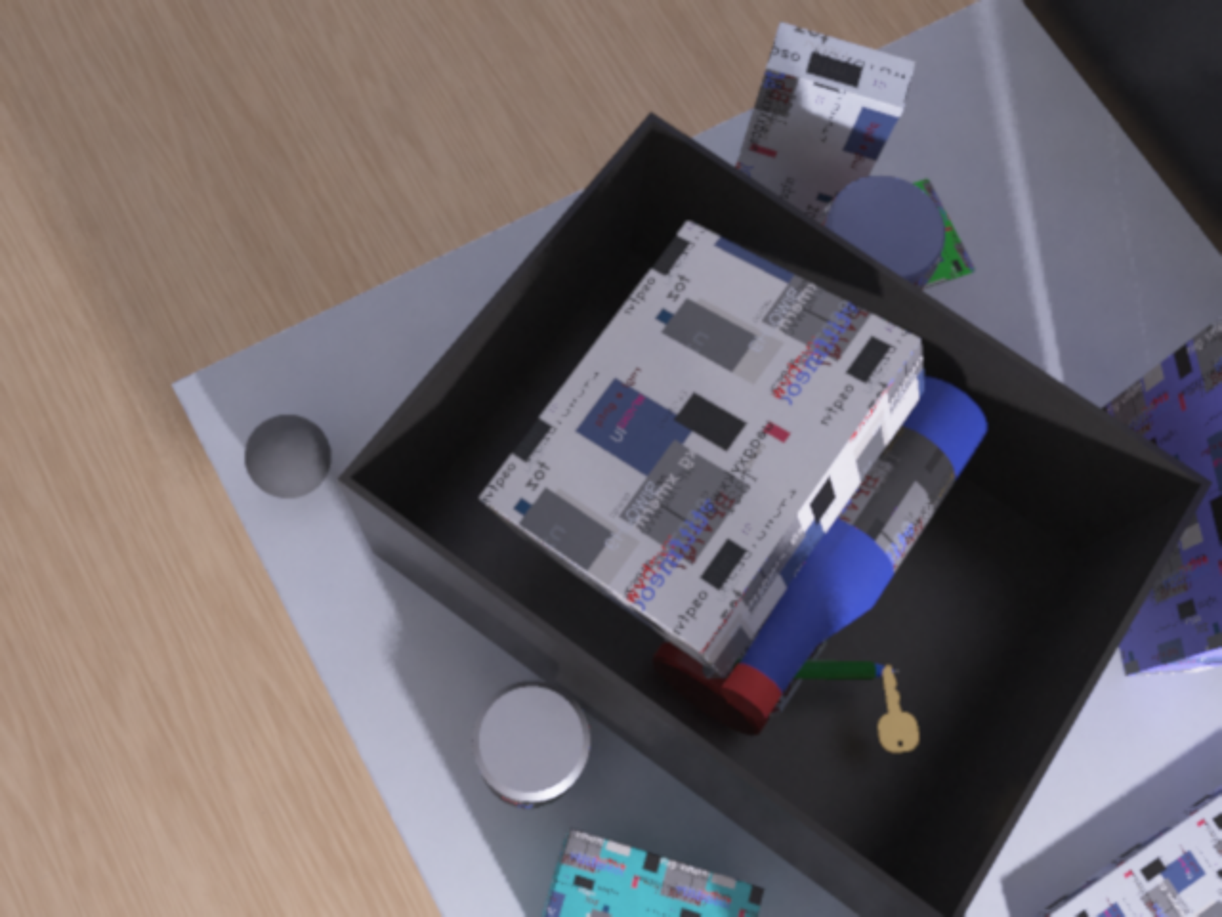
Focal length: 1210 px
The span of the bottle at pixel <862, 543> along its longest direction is 23.3 centimeters.
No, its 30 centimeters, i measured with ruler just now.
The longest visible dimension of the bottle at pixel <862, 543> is 30 centimeters.
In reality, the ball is 7 centimeters wide.
